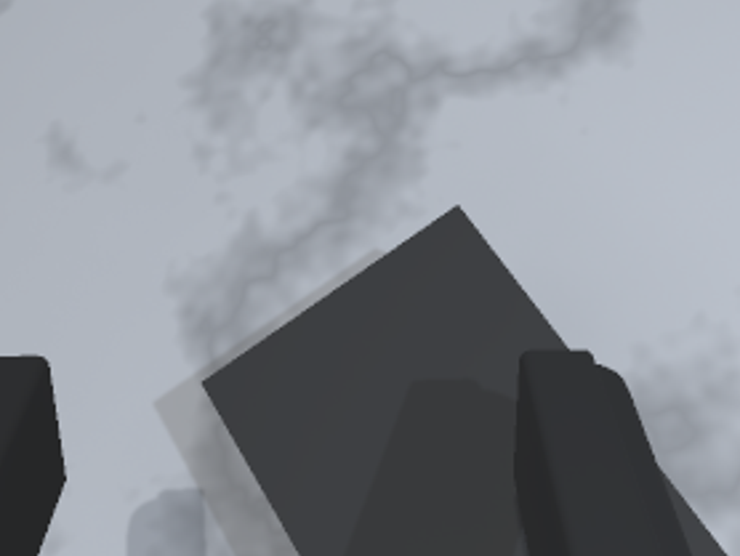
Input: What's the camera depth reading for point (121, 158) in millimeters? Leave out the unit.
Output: 246
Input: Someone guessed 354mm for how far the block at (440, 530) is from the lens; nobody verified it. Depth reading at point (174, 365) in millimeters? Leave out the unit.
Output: 224
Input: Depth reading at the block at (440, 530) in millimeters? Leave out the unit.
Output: 165
